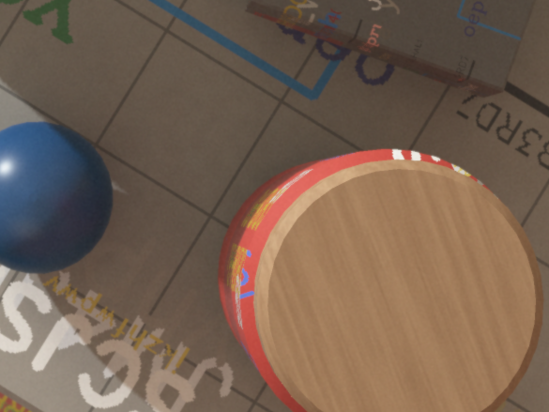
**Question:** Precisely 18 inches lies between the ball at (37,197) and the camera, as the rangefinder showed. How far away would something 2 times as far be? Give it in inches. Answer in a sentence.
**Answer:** Going by the figure you gave, it's 36 inches.

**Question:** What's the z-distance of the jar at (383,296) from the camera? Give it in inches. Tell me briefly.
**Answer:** 14.5 inches.

